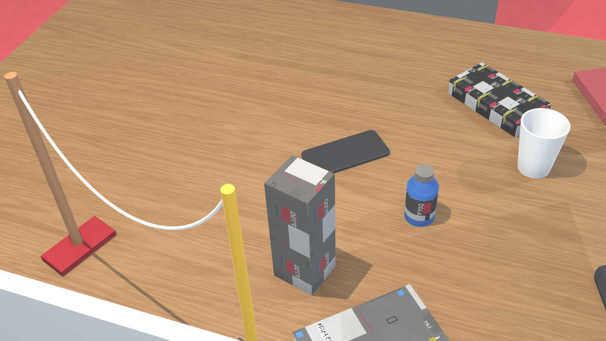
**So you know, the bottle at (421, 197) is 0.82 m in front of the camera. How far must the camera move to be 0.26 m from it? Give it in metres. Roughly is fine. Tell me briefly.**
That comes to 0.56 m.

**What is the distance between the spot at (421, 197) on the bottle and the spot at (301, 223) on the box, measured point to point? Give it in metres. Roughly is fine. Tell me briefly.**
0.18 m

